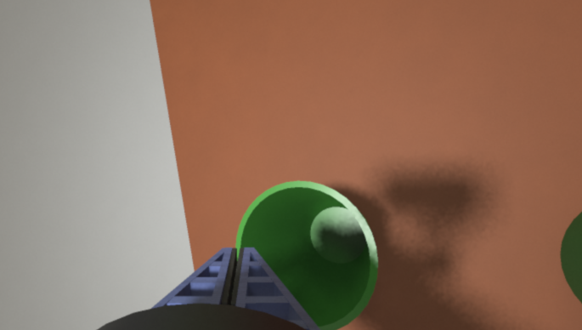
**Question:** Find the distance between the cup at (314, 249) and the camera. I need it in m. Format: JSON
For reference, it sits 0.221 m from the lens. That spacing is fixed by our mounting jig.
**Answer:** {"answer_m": 0.221}

